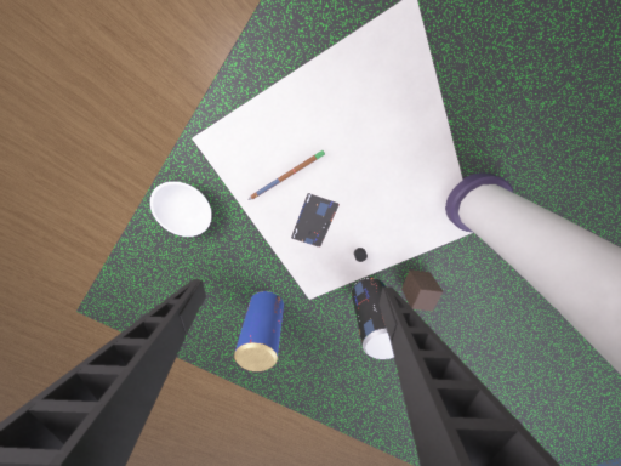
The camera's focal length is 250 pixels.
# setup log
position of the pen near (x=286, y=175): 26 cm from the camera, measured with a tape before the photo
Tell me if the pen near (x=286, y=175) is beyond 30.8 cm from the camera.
no
